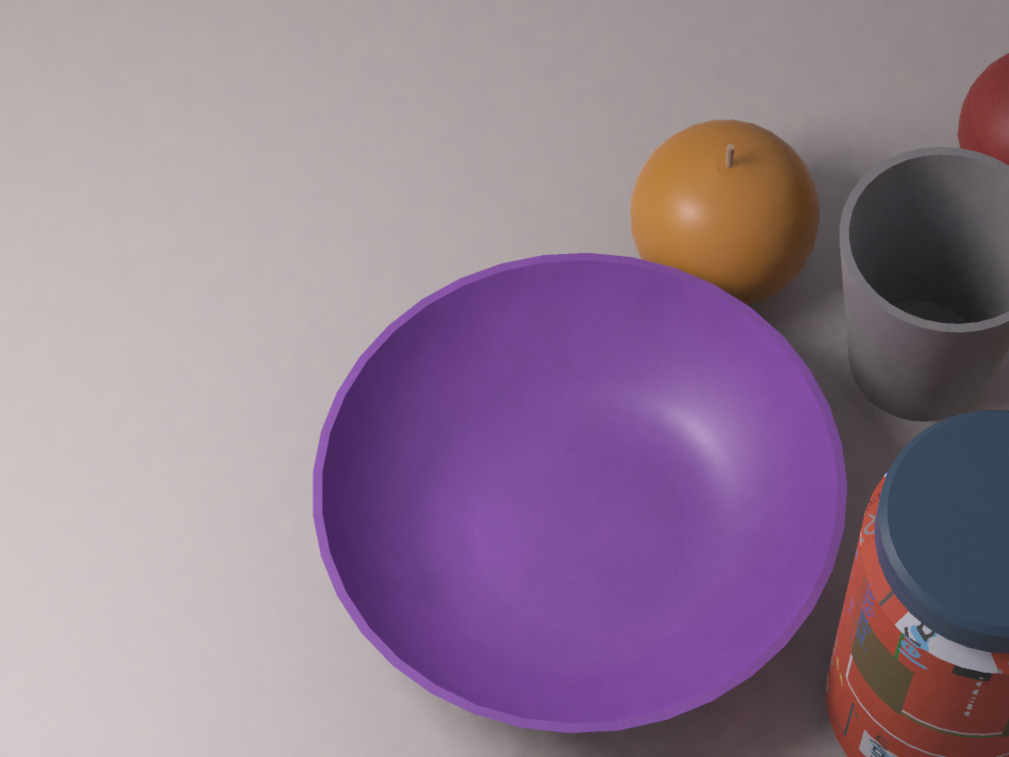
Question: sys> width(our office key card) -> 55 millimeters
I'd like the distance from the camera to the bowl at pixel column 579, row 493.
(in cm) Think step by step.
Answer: Actual size: about 16.8 cm
Edge pixels: (312, 493), (846, 493)
Apparent size = 846 - 312 = 534 px
Focal length: about 2280 px
Depth = focal length * actual size / apparent size = 2280 * 16.8 / 534 = 71.7 cm
